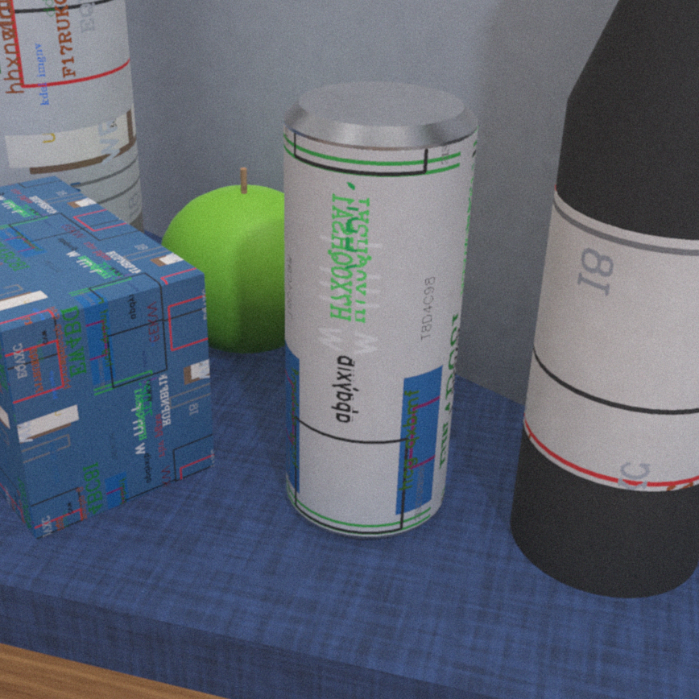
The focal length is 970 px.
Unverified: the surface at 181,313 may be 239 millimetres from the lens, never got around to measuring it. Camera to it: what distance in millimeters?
Roughly 306 millimetres.
